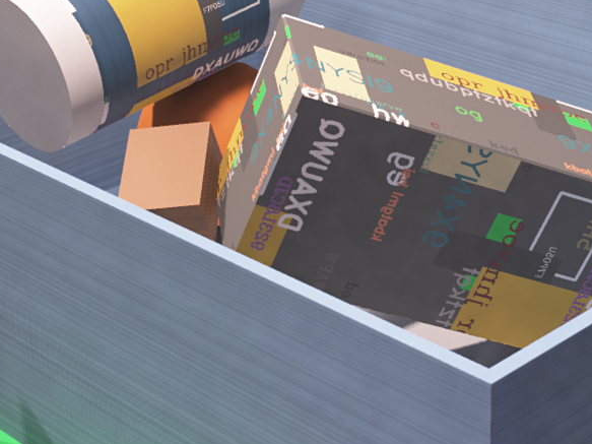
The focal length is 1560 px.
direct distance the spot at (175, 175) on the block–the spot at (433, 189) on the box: 9.6 cm
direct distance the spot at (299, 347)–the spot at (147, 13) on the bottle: 21.6 cm
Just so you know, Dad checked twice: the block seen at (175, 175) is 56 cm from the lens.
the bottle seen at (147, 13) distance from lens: 60.2 cm
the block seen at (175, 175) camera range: 56 cm
